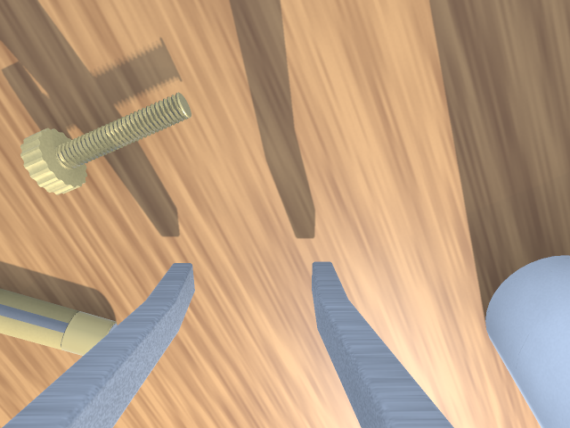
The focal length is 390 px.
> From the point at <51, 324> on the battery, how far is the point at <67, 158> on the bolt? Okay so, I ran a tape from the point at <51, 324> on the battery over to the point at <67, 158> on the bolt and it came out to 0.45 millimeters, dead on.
Roughly 62 millimeters. The 0.45 millimeters figure must have the wrong number or unit.
